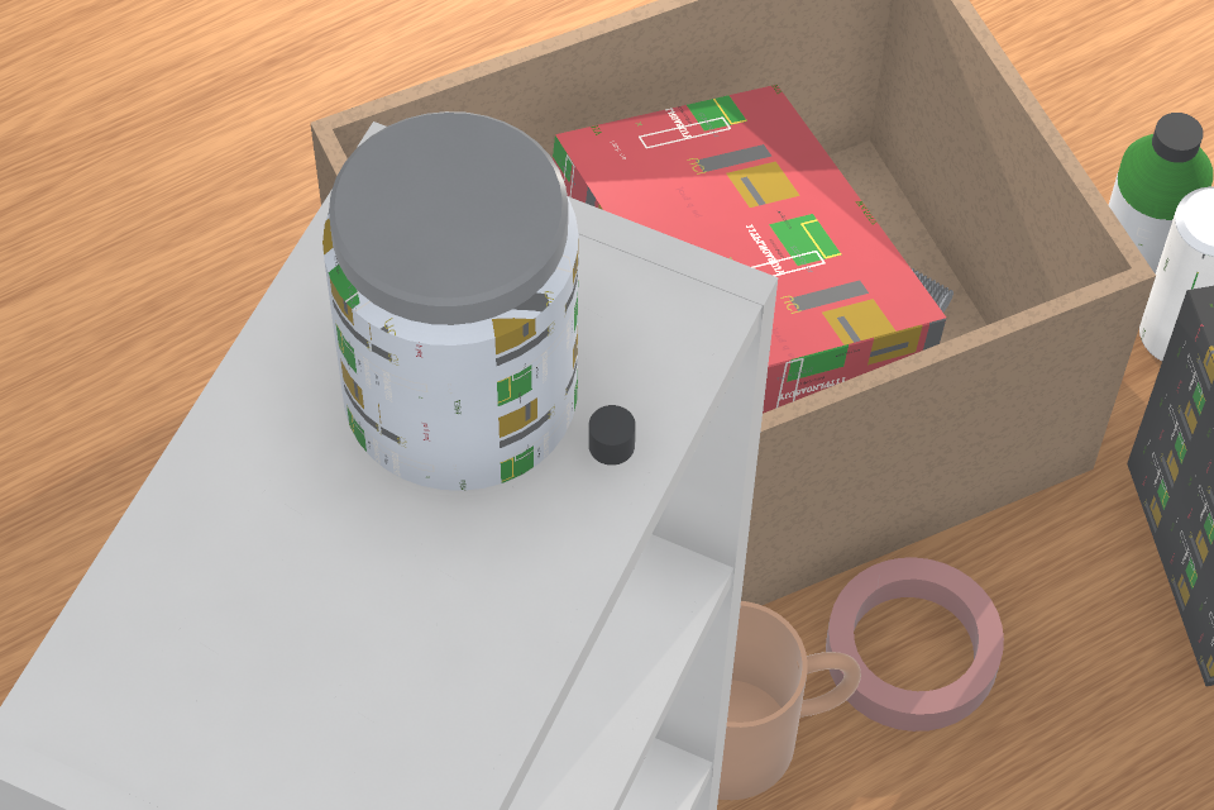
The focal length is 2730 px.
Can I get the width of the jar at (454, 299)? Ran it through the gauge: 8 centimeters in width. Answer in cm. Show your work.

True size = 8.0 cm (as stated)
Answer: 8.0 cm
